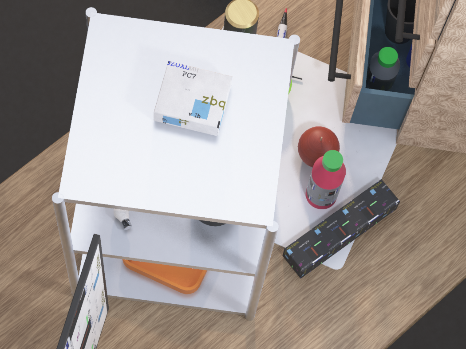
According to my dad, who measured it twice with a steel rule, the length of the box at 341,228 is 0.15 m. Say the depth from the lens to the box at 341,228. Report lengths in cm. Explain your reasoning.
True size ≈ 15.0 cm (as stated)
Edge pixels: (290, 265), (391, 191)
Size in the image = √((391 − 290)² + (265 − 191)²) = 125 px
Focal length ≈ 1350 px
Depth = focal length × true size / size in the image = 1350 × 15.0 / 125 = 162.0 cm
